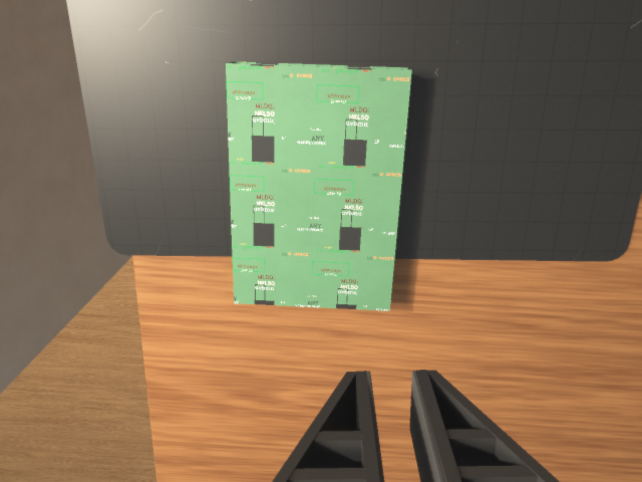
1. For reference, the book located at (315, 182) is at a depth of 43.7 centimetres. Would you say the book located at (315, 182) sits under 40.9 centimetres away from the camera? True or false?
false
